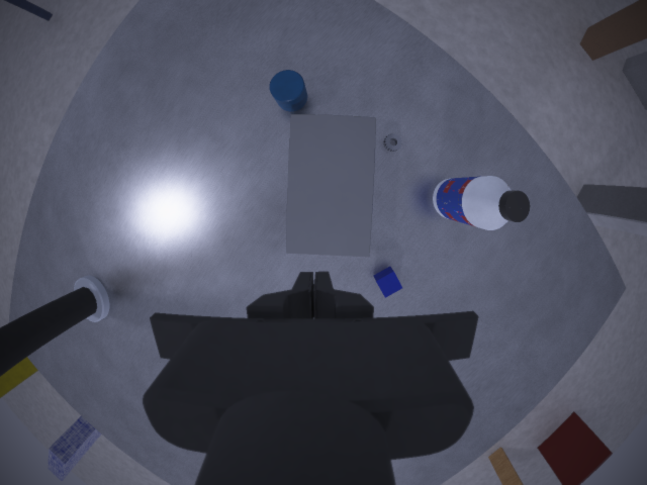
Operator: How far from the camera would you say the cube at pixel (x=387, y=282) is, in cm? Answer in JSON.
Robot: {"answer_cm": 40.1}
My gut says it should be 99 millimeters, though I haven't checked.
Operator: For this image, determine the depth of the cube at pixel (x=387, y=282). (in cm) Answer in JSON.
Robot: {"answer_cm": 40.1}
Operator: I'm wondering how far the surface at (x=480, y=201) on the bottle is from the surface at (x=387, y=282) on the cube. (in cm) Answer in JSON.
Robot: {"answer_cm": 17.5}
